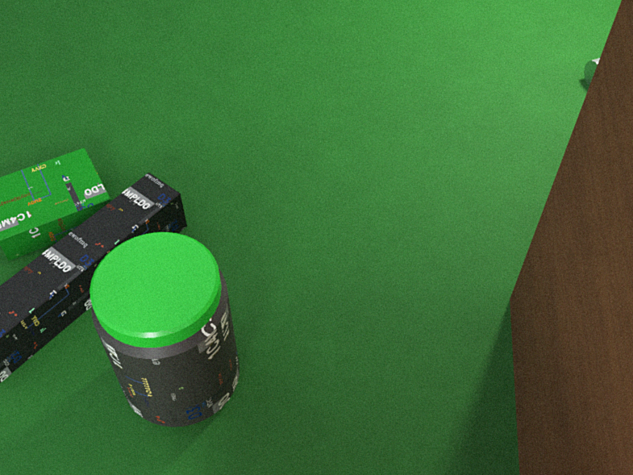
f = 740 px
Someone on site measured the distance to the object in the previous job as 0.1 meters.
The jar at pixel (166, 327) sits 0.415 meters from the camera.
